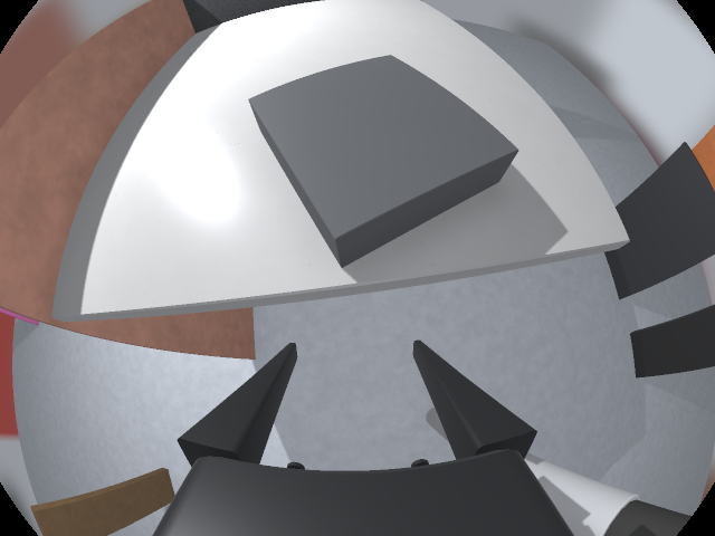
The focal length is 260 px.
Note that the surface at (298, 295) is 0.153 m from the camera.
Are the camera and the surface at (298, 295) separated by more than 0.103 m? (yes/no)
Yes.
